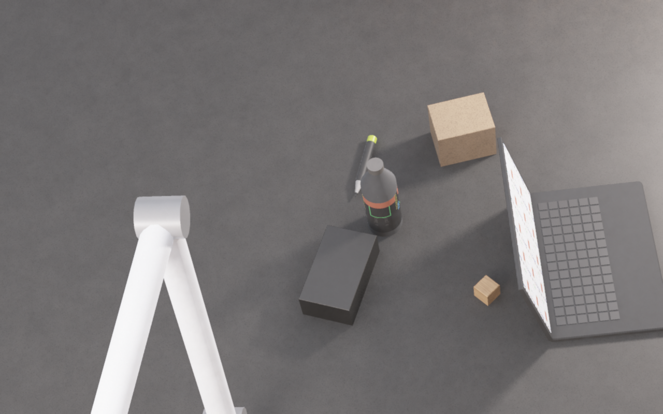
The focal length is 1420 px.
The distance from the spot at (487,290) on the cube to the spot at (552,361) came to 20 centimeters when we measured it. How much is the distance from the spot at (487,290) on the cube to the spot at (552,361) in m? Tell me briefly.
From what you told me, 0.2 m.
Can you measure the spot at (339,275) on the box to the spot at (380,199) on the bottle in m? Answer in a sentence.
It comes to 0.18 m.
